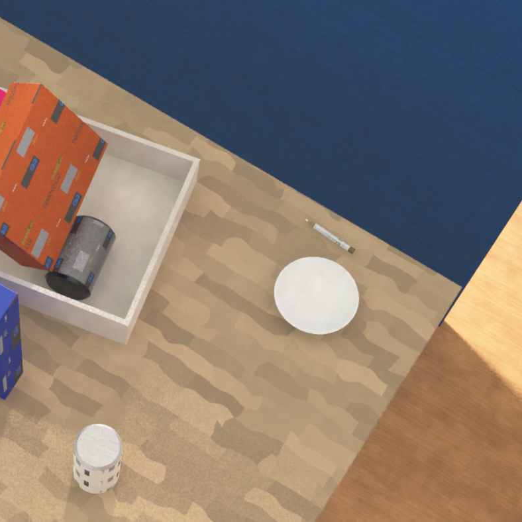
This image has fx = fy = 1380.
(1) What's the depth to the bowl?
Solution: About 2.09 m
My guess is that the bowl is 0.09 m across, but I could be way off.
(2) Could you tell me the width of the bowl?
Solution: About 0.13 m
